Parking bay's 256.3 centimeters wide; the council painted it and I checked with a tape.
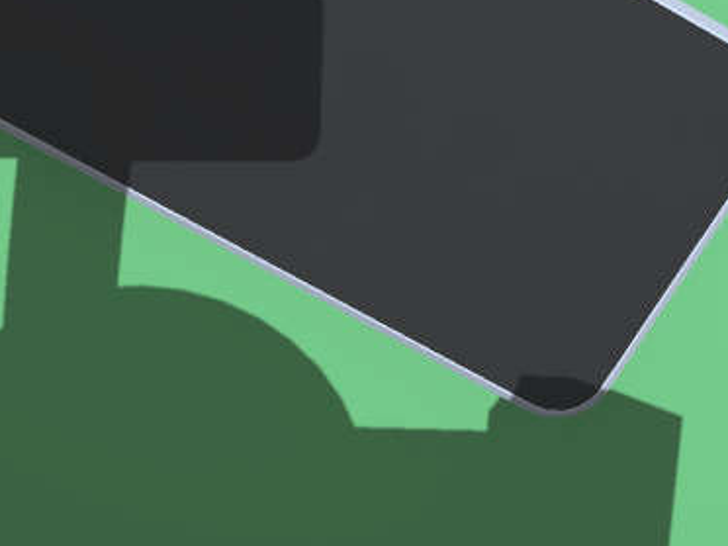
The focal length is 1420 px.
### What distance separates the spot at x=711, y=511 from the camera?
around 25.8 centimeters

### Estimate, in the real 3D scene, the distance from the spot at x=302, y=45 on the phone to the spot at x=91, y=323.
around 6.3 centimeters

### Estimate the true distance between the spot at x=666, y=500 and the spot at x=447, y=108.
around 8.4 centimeters

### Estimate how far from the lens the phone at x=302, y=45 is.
around 22.2 centimeters

